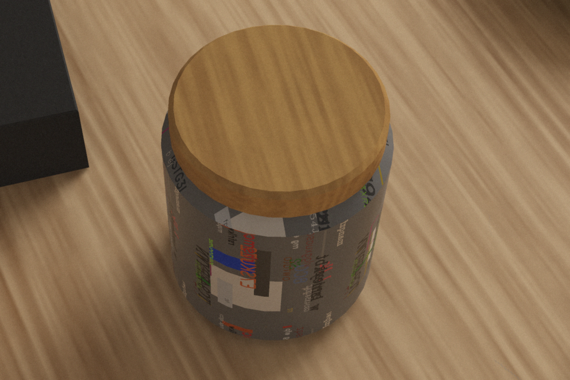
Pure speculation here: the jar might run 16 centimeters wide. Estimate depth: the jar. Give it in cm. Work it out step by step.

Physical size ≈ 8.2 cm
Endpoints: (165, 192), (389, 171)
Size in the image = sqrt((389 - 165)^2 + (192 - 171)^2) = 225 px
Focal length ≈ 1080 px
Distance = focal length * physical size / size in the image = 1080 * 8.2 / 225 = 39.4 cm
